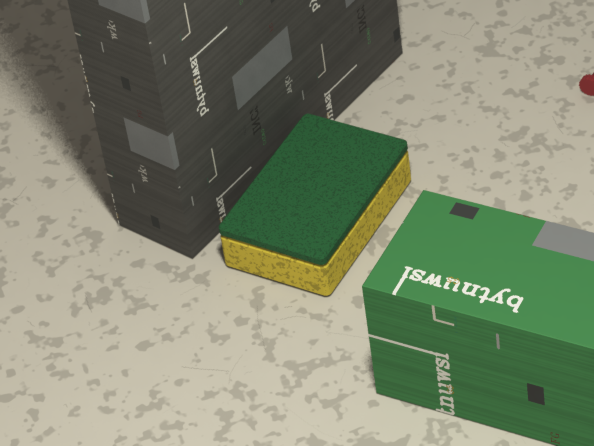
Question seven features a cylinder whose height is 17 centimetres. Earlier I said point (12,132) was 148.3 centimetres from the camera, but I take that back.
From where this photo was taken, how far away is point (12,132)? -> Close to 139.2 centimetres.
